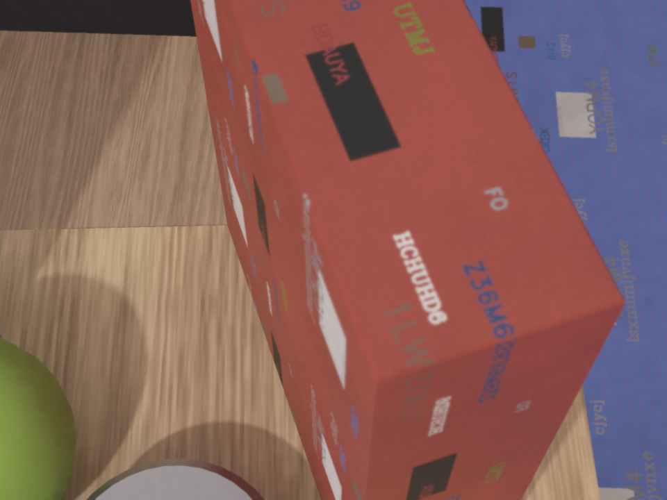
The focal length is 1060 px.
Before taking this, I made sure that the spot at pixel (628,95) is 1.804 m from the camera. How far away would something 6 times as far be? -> 10.824 m
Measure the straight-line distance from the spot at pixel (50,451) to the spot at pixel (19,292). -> about 0.151 m
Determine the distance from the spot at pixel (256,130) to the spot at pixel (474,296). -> about 0.121 m
